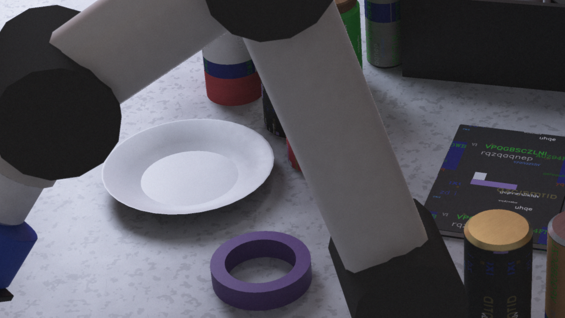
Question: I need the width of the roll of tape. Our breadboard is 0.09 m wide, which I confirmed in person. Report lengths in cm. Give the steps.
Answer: Distance ≈ 150.4 cm
Endpoints: (211, 275), (310, 266)
Size in pixels = √((310 - 211)² + (275 - 266)²) = 99 px
Focal length ≈ 1440 px
Actual size = distance · size in pixels / focal length = 150.4 · 99 / 1440 = 10.3 cm
